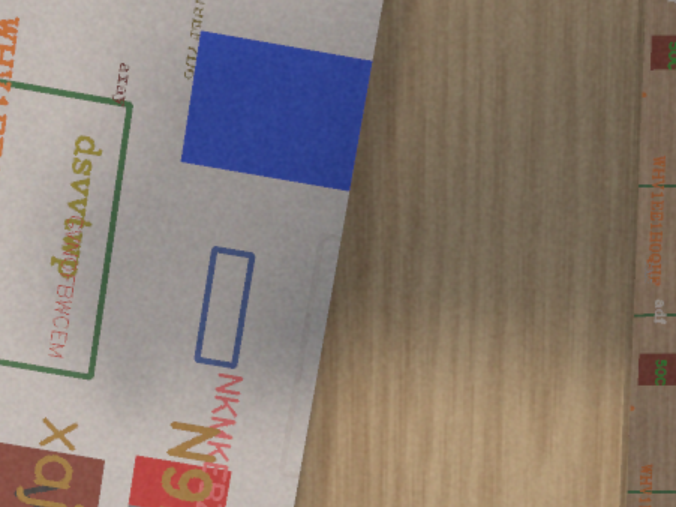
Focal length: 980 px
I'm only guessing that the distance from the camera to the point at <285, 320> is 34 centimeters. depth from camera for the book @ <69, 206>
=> 16.9 centimeters
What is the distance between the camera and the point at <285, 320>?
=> 17.2 centimeters
